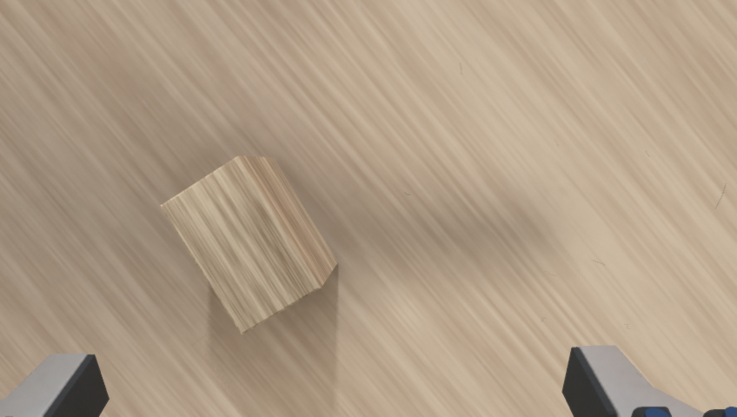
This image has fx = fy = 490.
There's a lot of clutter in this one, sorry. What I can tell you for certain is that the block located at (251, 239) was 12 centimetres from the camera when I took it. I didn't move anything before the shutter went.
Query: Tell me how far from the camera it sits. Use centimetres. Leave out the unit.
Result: 12
